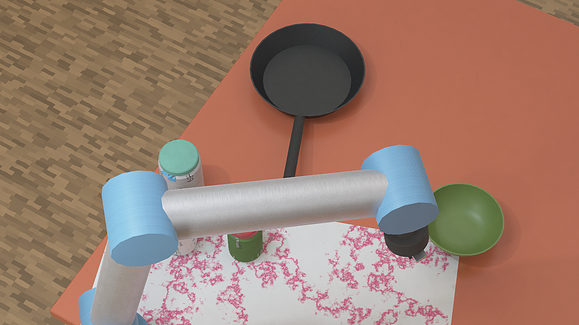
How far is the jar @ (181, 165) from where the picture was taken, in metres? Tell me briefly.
Somewhere near 1.92 m.

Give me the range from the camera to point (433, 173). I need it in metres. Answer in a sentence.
It's about 2.07 m away.

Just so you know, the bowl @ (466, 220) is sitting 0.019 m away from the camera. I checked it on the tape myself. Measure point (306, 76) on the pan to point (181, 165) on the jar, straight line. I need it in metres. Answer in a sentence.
It's about 0.4 m.

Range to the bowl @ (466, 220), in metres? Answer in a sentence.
Roughly 2.01 m. The 0.019 m figure must have the wrong number or unit.

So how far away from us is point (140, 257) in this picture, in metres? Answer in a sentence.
It's about 1.49 m away.

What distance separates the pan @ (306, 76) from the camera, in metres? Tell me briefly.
2.19 m or so.

